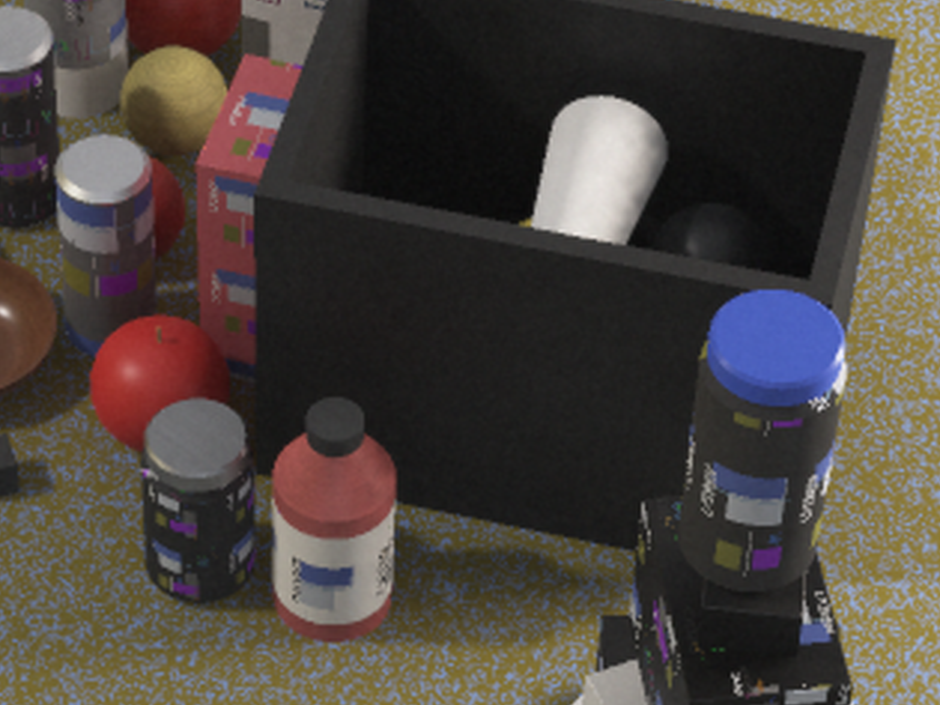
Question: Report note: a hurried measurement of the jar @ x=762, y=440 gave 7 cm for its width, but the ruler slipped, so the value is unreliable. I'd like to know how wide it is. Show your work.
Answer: Distance ≈ 168.4 cm
Opposite edges: (694, 428), (829, 452)
Span in the image = √((829 - 694)² + (452 - 428)²) = 137 px
Focal length ≈ 3840 px
Actual span = distance · span in the image / focal length = 168.4 · 137 / 3840 = 6.0 cm
